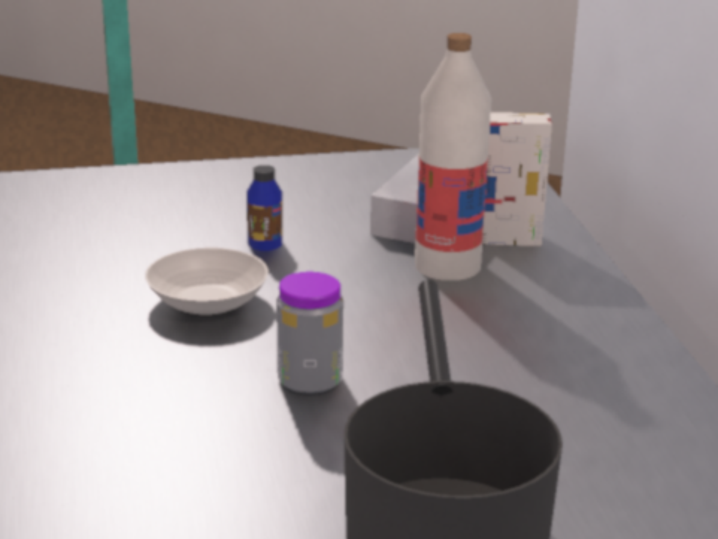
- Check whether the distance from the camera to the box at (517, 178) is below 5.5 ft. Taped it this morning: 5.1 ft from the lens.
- Yes.
